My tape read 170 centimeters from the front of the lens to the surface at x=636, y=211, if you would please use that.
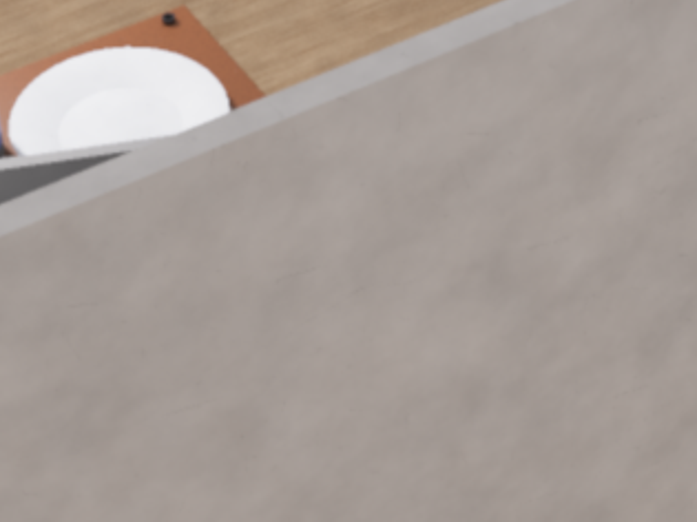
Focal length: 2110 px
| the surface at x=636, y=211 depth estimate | 170 centimeters |
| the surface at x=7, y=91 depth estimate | 266.3 centimeters |
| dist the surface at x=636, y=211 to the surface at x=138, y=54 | 111.5 centimeters |
